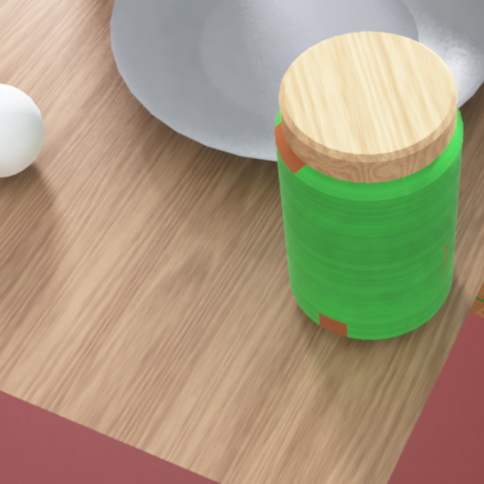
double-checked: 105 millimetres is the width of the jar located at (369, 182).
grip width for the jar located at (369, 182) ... 105 millimetres
